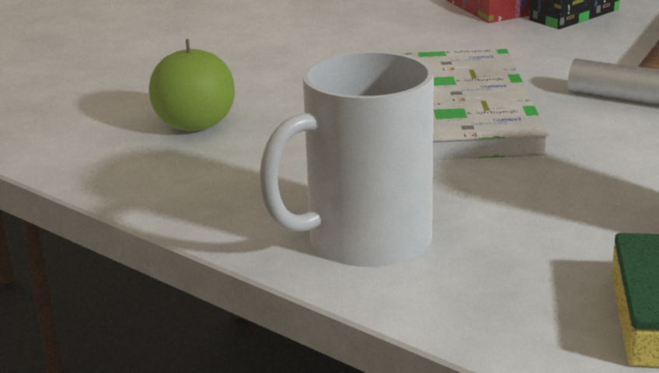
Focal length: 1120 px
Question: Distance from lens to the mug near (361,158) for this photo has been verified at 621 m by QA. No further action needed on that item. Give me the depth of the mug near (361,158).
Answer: It looks closer to 621 mm, so I'd double-check that 621 m.

